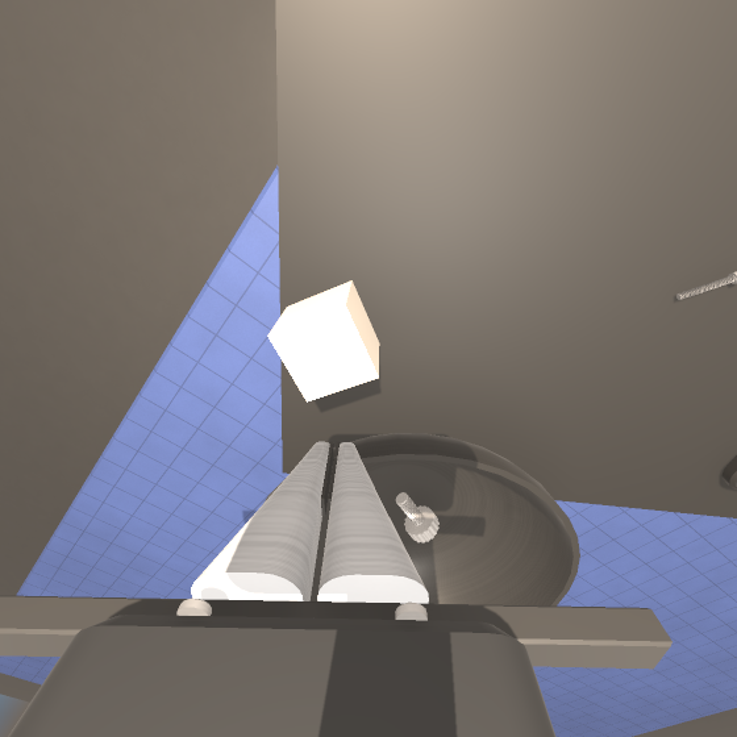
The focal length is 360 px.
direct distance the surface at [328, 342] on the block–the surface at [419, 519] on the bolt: 128 millimeters
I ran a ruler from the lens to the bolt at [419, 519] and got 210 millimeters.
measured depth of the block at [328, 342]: 137 millimeters
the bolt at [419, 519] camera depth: 210 millimeters
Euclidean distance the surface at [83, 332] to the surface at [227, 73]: 915 millimeters
